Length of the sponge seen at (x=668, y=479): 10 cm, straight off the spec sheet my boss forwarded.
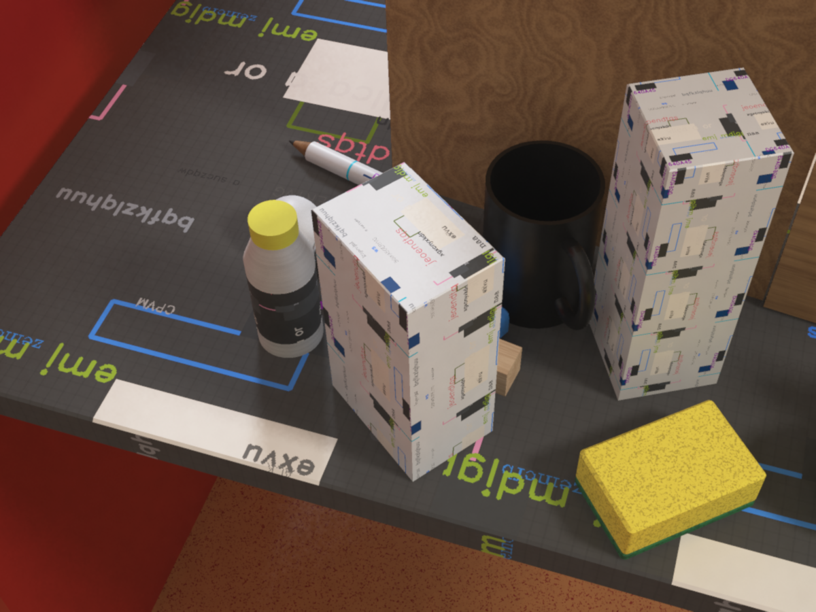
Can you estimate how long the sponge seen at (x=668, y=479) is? 10 cm
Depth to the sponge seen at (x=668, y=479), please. 67.2 cm
